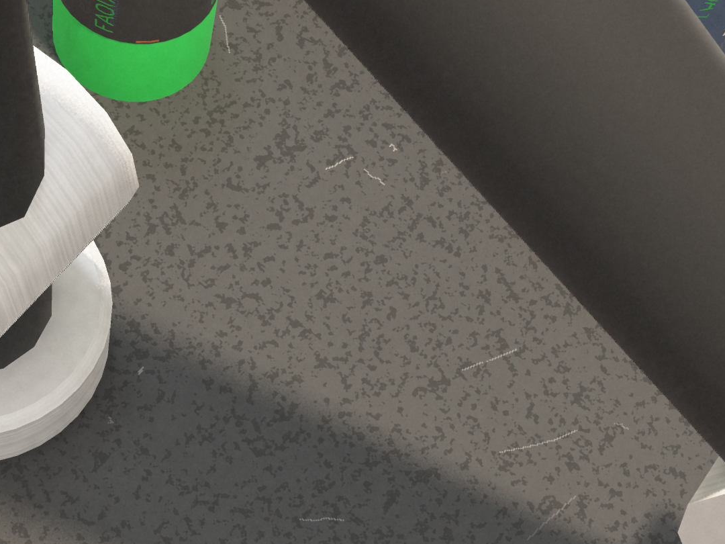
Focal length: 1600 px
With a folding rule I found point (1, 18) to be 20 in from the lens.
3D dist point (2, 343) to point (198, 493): 5 in
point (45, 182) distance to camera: 24 in
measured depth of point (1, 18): 20 in
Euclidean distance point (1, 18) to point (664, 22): 8.6 in
